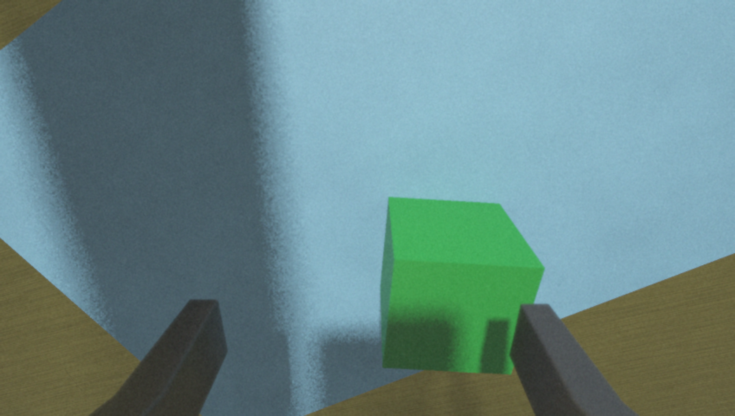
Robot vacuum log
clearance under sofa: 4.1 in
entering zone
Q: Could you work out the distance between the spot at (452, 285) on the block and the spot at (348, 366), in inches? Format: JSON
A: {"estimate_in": 4.4}
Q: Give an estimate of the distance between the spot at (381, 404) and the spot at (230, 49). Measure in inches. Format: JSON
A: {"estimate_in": 7.9}
